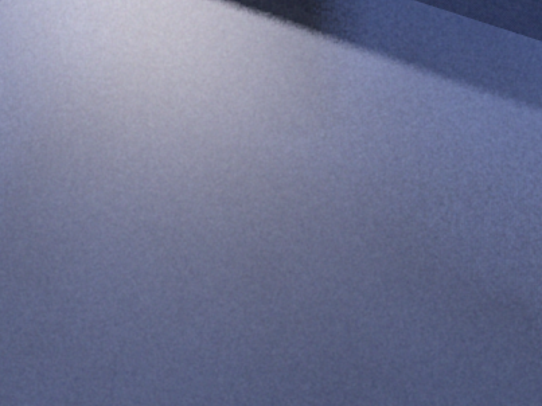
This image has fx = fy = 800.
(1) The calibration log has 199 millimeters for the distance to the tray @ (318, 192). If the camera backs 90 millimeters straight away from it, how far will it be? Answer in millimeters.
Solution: That comes to 289 millimeters.
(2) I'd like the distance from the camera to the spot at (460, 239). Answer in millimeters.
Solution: The z-distance from the camera to the spot at (460, 239) is 188 millimeters.
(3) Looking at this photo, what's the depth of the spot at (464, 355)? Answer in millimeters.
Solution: The camera is separated from the spot at (464, 355) by 182 millimeters.
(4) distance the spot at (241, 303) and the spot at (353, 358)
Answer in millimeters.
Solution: The 3D distance between the spot at (241, 303) and the spot at (353, 358) comes to 31 millimeters.
